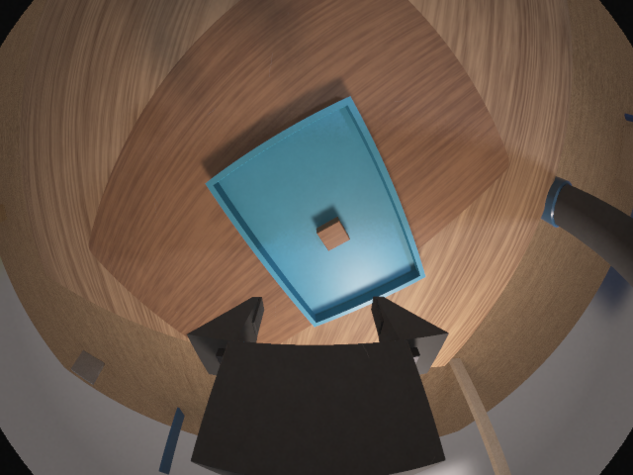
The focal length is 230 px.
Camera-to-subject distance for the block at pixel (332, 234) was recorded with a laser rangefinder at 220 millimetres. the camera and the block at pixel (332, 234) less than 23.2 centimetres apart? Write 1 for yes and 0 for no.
1
